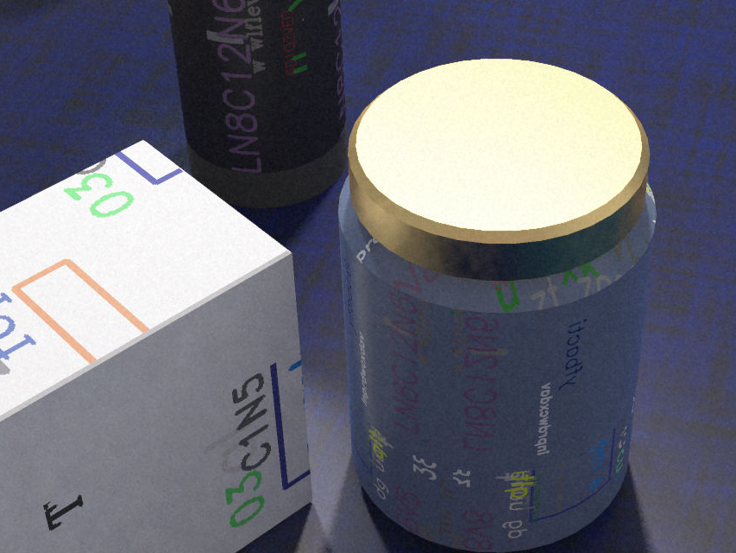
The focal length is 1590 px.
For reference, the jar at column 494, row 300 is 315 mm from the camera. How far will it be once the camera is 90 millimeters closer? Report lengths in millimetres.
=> 225 millimeters
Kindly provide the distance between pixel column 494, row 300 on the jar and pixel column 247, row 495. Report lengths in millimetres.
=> 85 millimeters
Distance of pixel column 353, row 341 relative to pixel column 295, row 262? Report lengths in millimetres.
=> 103 millimeters
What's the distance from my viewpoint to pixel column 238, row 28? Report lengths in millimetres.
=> 427 millimeters
